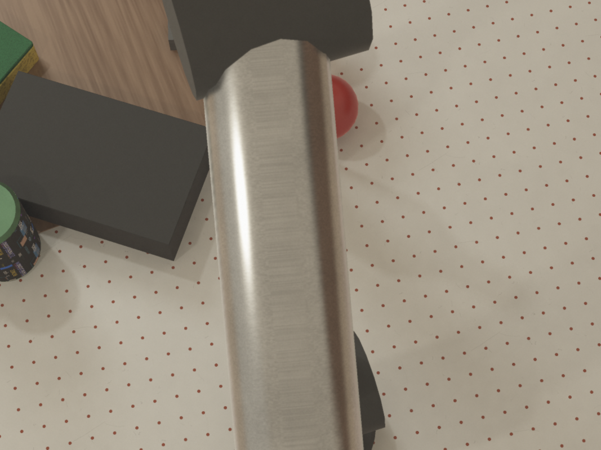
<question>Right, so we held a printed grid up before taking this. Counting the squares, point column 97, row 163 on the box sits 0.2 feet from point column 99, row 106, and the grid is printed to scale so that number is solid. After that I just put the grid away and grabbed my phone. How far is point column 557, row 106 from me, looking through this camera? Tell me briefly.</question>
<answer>It's 4.2 feet away.</answer>
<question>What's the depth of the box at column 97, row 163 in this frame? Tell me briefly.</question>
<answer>It's 3.9 feet away.</answer>
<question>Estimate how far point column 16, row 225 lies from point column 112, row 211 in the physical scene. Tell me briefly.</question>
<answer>Straight line: 0.3 feet.</answer>
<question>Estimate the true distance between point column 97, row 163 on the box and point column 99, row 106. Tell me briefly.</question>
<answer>It's 0.2 feet.</answer>
